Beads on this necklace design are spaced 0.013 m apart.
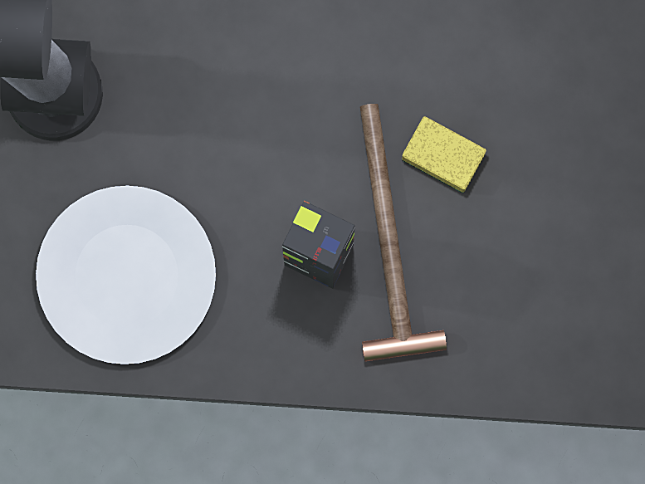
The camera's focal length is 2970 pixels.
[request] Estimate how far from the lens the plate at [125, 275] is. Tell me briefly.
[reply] The plate at [125, 275] sits about 3.98 m away.
